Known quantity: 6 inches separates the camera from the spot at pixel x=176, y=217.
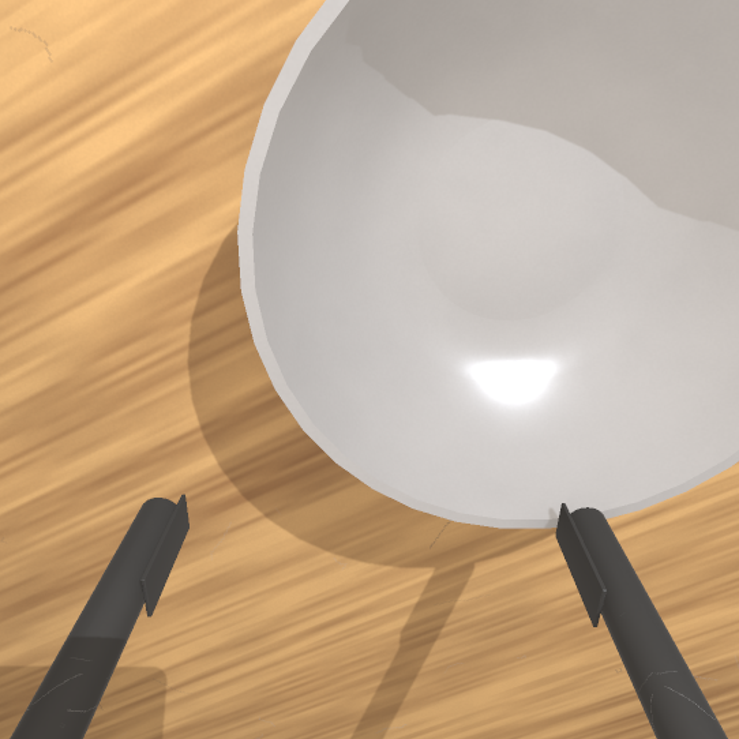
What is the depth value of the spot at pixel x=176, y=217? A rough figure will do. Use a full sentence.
Measured from the camera, the spot at pixel x=176, y=217 is 6 inches away.
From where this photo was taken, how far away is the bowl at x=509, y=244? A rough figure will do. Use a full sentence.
Relative to the camera, the bowl at x=509, y=244 sits at a depth of 6 inches.
